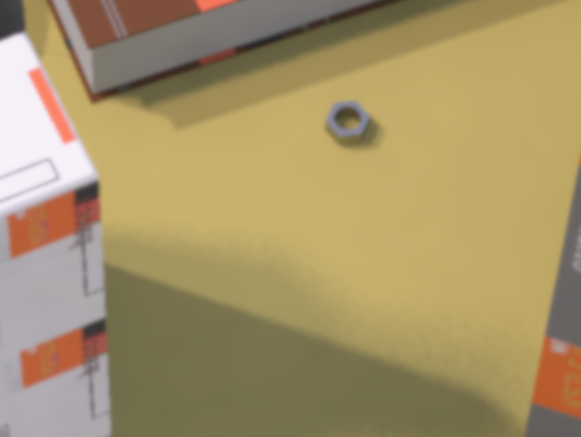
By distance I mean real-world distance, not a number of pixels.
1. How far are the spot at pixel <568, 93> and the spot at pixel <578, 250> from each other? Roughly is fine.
8 inches
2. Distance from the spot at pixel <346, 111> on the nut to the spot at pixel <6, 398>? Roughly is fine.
7 inches
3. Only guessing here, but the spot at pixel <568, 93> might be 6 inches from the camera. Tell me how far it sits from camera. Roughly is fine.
35 inches
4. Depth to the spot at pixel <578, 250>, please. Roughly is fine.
27 inches
